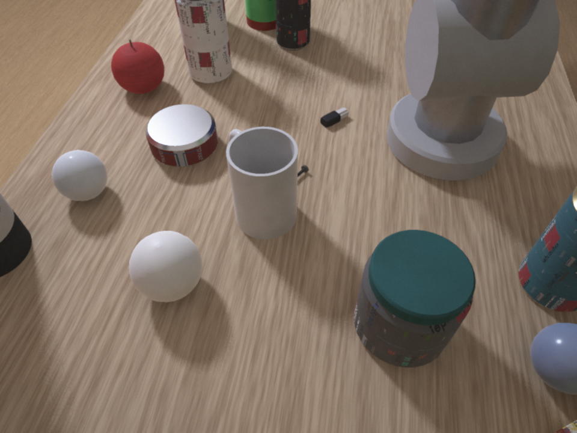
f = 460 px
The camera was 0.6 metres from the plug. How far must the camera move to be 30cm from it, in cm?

That comes to 30cm.

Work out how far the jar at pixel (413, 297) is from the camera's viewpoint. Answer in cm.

That's 34cm.

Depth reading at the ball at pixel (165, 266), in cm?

The camera is 39.9cm from the ball at pixel (165, 266).

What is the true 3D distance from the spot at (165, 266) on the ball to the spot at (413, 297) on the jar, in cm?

It comes to 21cm.

